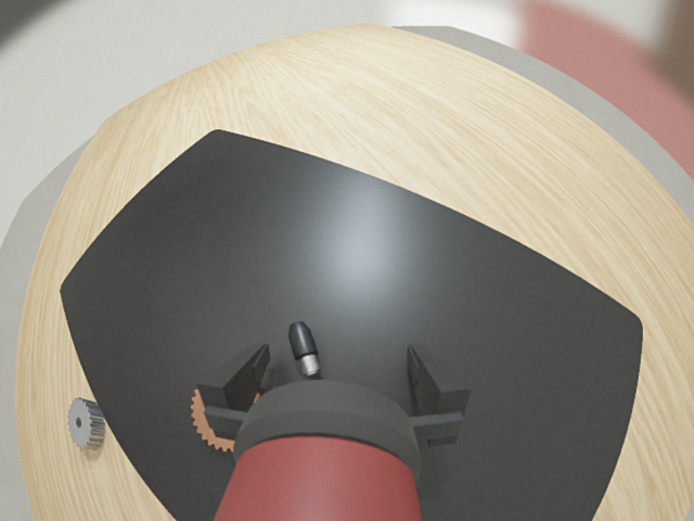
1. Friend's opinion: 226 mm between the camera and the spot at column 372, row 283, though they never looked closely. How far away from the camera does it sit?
209 mm
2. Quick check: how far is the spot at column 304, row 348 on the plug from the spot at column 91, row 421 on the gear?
221 mm
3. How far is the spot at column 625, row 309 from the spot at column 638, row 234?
141 mm
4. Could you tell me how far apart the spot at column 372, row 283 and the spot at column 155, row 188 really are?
337 mm
